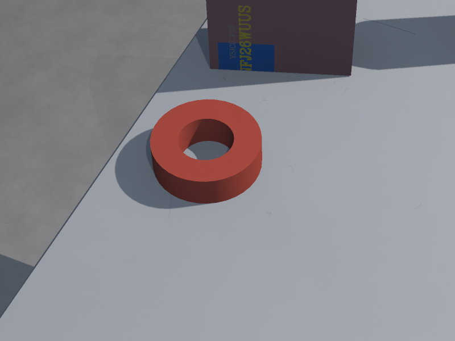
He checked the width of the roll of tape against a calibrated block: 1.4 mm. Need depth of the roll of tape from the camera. 557 mm
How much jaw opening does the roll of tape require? Roughly 62 mm. The 1.4 mm figure must have the wrong number or unit.
